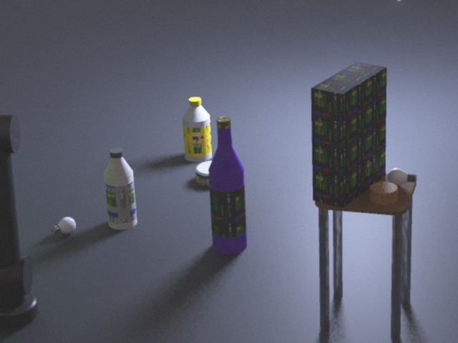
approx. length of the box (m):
0.25
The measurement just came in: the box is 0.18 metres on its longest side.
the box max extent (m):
0.18
